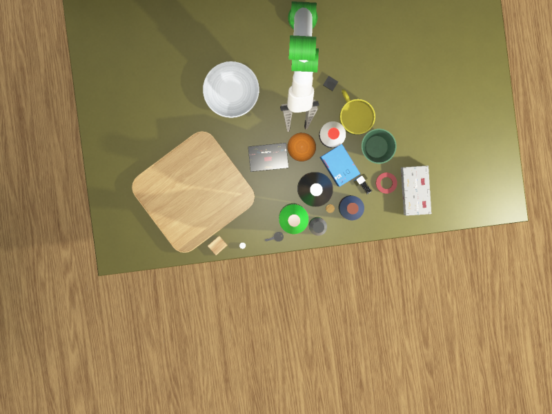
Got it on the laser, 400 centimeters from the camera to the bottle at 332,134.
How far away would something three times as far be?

It works out to 1200 centimeters.

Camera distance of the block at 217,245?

418 centimeters from the camera.

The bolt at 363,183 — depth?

418 centimeters.

